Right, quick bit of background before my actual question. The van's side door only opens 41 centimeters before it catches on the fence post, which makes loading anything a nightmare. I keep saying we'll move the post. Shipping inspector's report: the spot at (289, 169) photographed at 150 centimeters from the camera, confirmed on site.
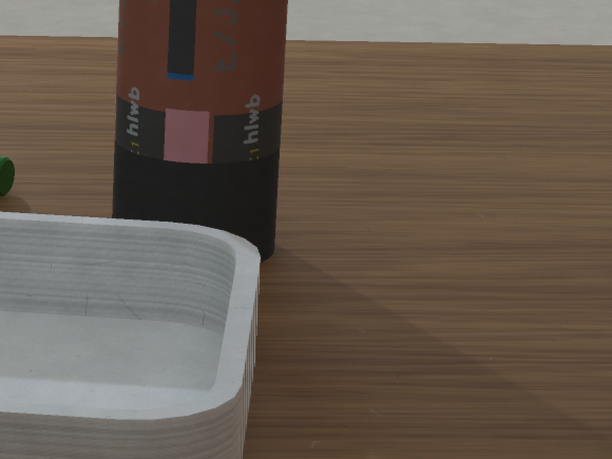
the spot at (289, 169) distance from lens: 150 centimeters.
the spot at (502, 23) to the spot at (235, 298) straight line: 638.1 centimeters.
